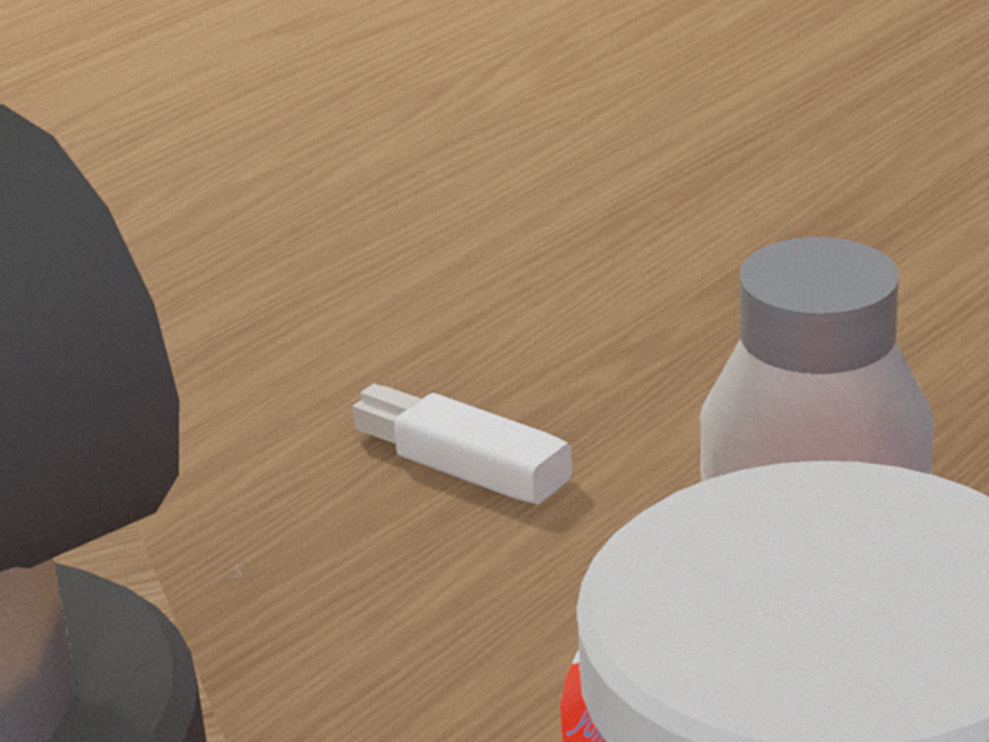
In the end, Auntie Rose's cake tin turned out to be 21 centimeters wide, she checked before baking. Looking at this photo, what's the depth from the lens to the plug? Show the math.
True size ≈ 1.7 cm
Edge pixels: (450, 473), (473, 408)
Size in pixels = sqrt((473 - 450)^2 + (473 - 408)^2) = 69 px
Focal length ≈ 2430 px
Depth = focal length * true size / size in pixels = 2430 * 1.7 / 69 = 59.9 cm
